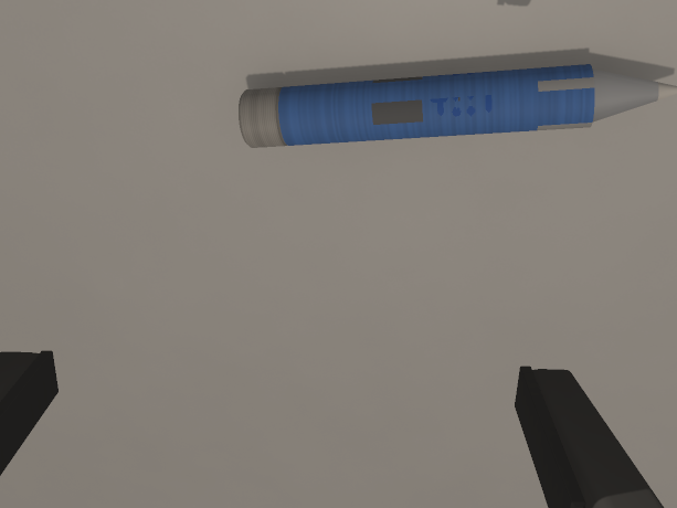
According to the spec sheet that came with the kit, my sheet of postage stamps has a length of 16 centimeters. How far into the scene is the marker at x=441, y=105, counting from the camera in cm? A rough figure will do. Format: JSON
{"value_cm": 21}
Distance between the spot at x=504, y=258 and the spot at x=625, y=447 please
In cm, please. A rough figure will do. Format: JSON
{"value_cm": 12}
